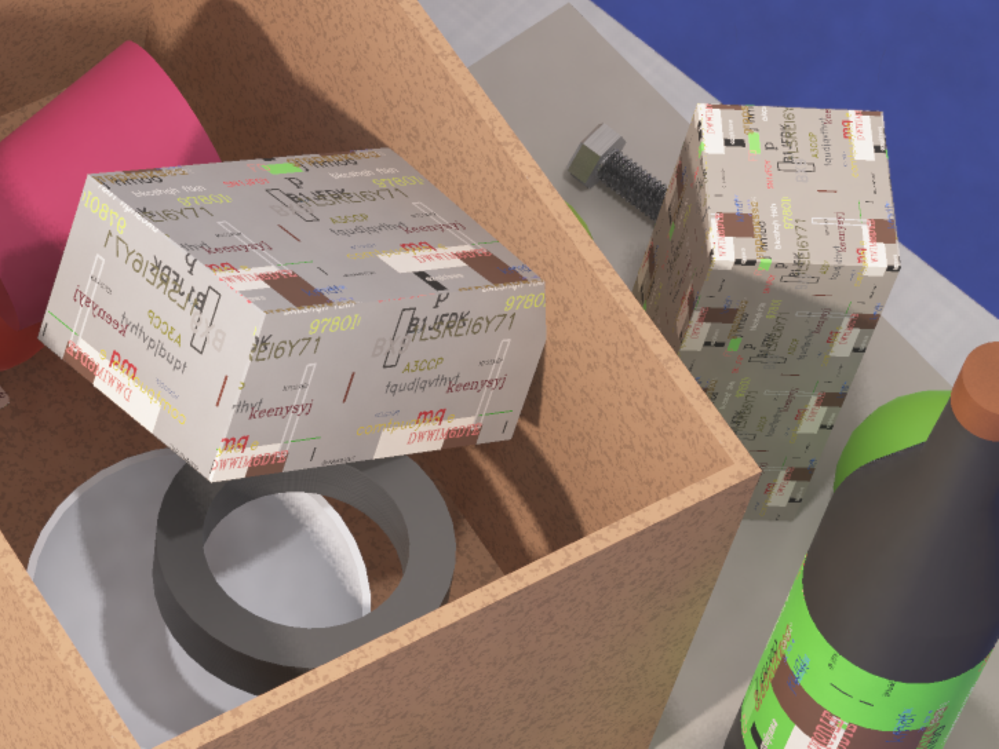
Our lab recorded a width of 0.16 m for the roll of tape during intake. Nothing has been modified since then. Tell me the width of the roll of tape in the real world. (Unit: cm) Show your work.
Actual size: about 16.0 cm (given)
Answer: 16.0 cm
